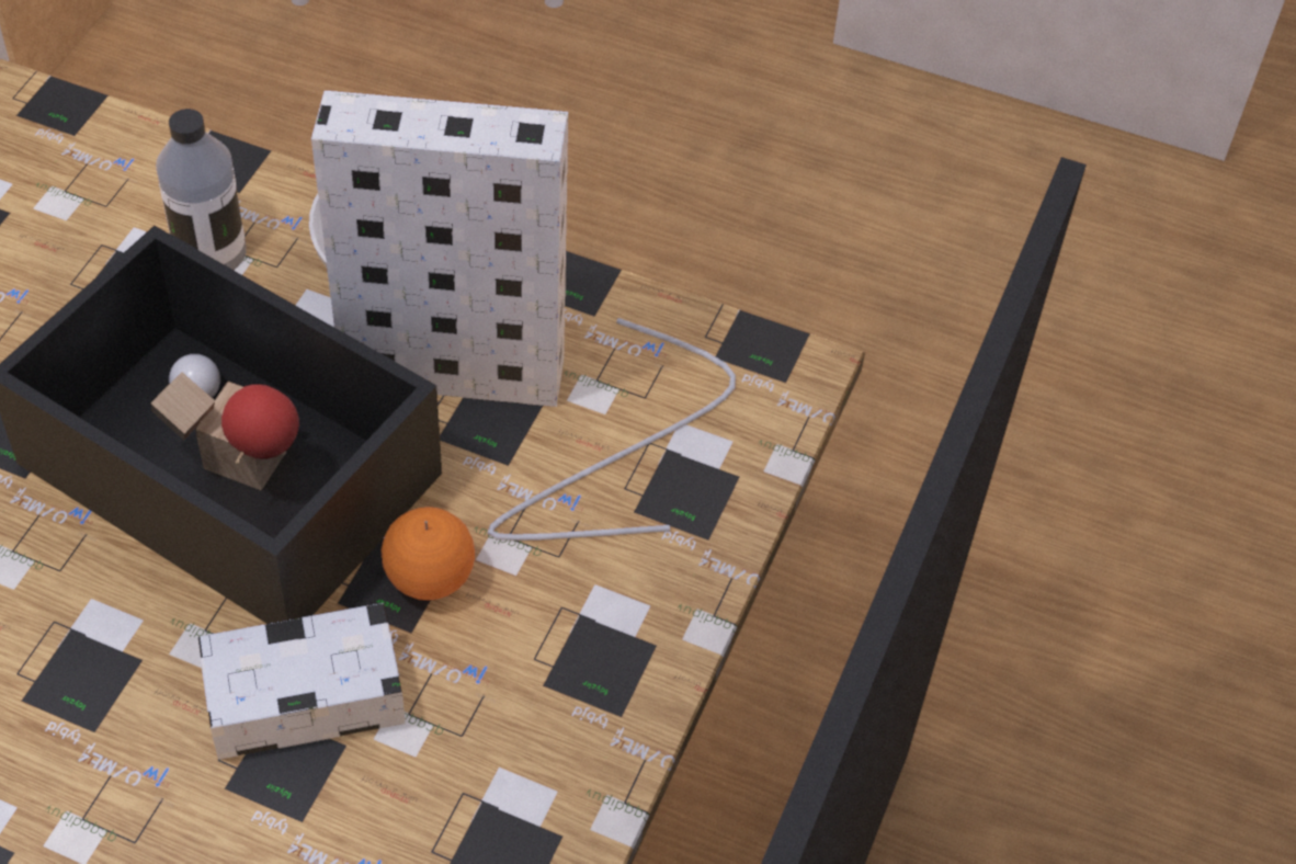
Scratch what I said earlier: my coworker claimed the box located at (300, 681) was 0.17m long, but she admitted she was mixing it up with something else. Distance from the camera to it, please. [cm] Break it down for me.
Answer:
Physical size ≈ 14.5 cm
Edges: (206, 698), (396, 663)
Size in pixels = √((396 − 206)² + (698 − 663)²) = 193 px
Focal length ≈ 2050 px
Depth = focal length × physical size / size in pixels = 2050 × 14.5 / 193 = 154.0 cm
